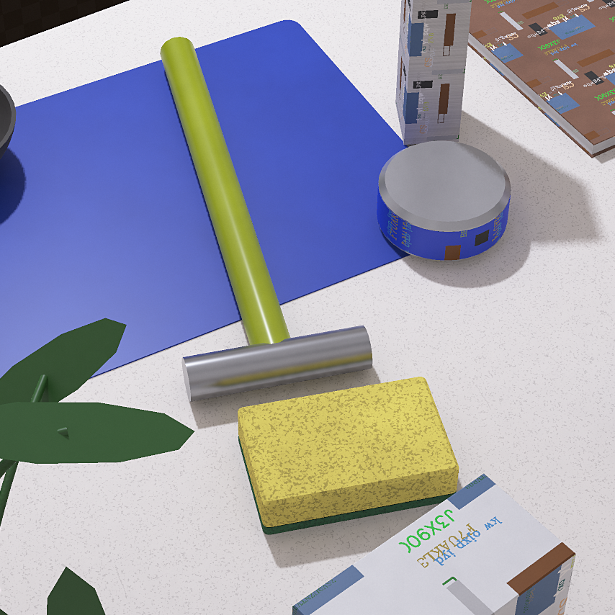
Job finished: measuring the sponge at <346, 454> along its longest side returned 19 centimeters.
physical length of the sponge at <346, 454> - 19 centimeters
